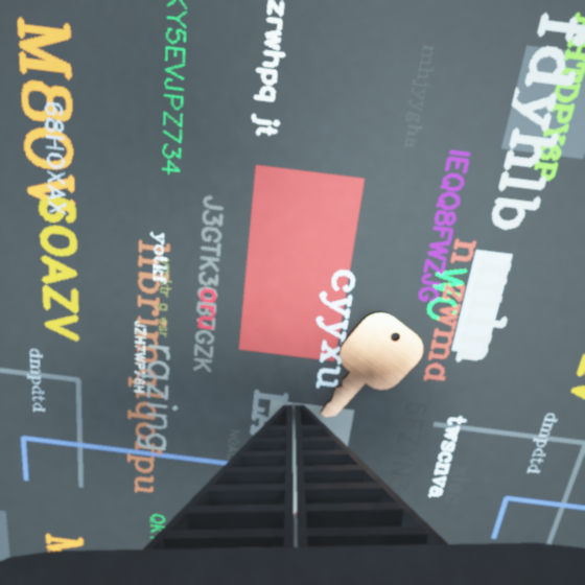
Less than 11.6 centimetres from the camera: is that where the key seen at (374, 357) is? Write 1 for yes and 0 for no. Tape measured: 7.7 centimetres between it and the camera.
1

